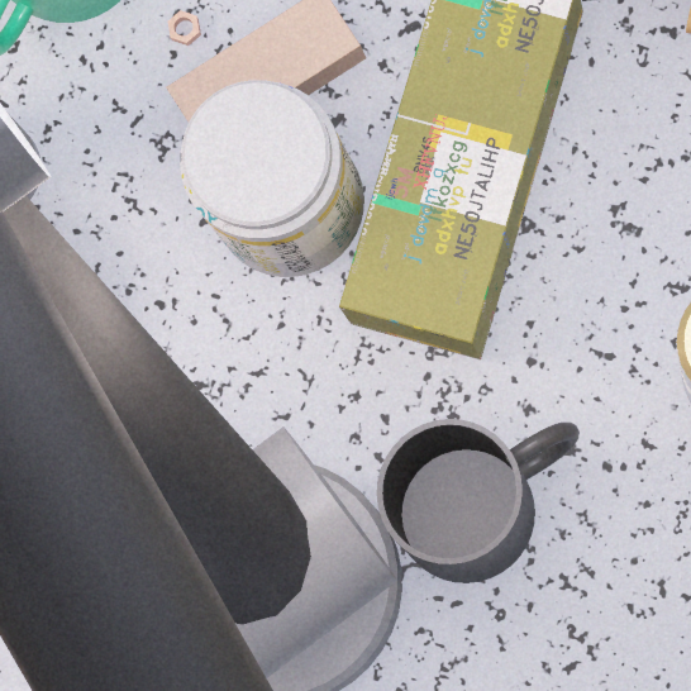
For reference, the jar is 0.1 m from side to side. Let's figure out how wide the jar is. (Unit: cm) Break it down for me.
Real size = 10.0 cm (your figure)
So the width is 10.0 cm.
